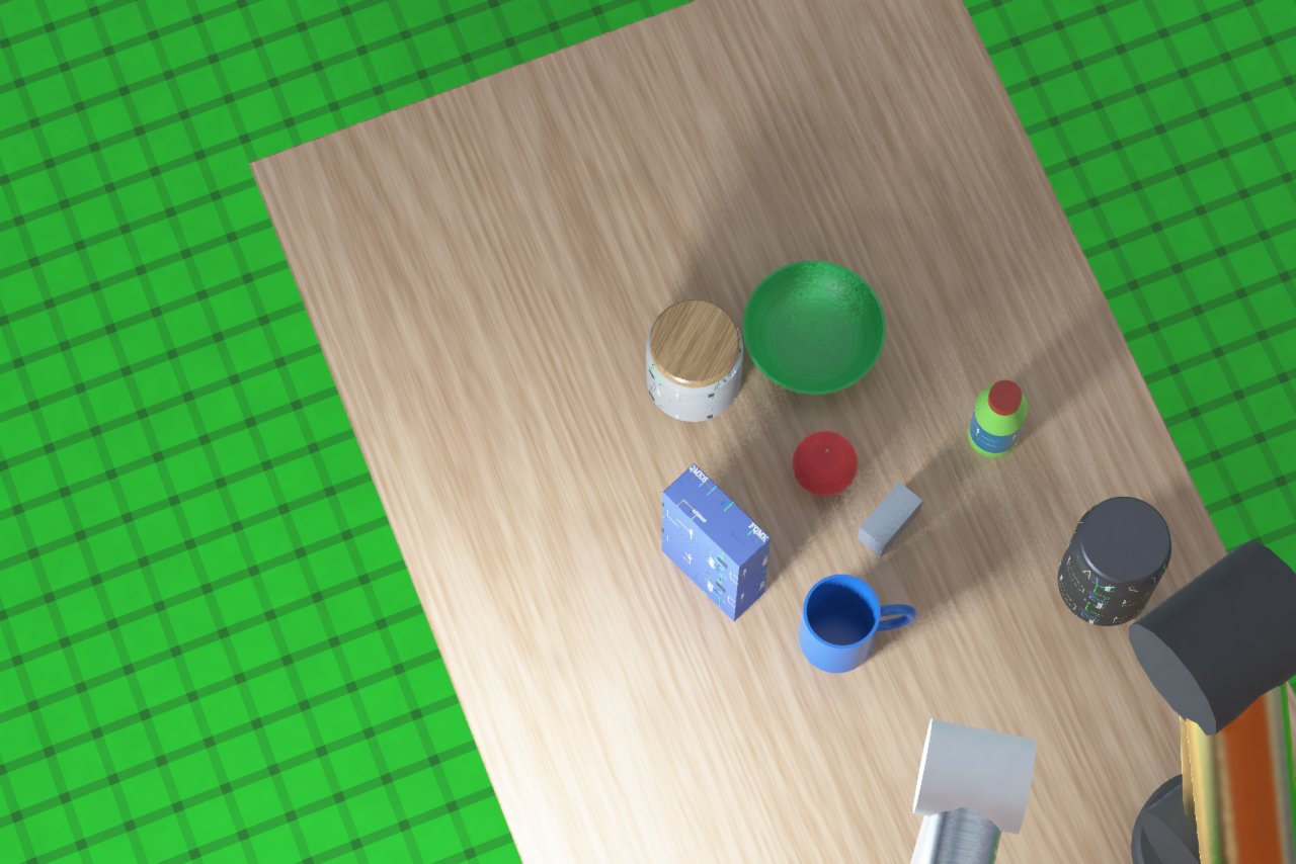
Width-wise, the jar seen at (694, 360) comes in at 0.09m.
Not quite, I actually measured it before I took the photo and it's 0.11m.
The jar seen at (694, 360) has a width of 0.11m.
